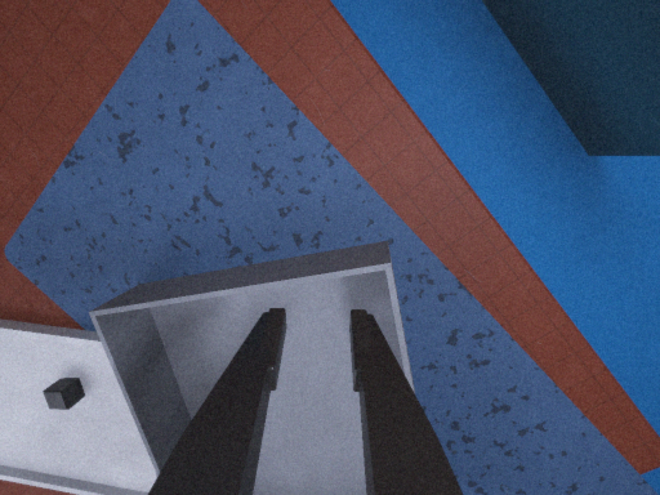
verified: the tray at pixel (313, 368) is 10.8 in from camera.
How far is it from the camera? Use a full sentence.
Measured from the camera, the tray at pixel (313, 368) is 10.8 in away.
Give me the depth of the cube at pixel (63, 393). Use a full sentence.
The depth of the cube at pixel (63, 393) is 11.6 in.
